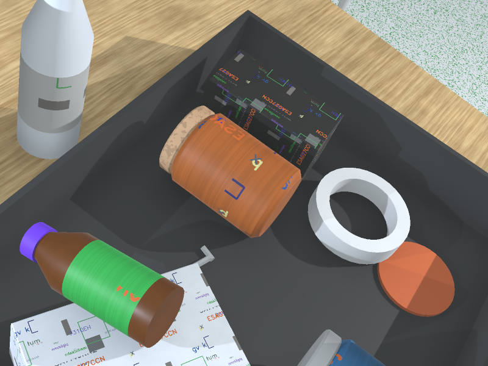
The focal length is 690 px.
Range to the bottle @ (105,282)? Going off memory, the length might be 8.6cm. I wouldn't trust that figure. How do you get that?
Actual span ~ 13.5 cm
Edges: (25, 233), (173, 322)
Span in the image = sqrt((173 - 25)**2 + (322 - 233)**2) = 173 px
Depth = focal length * actual span / span in the image = 690 * 13.5 / 173 = 53.8 cm
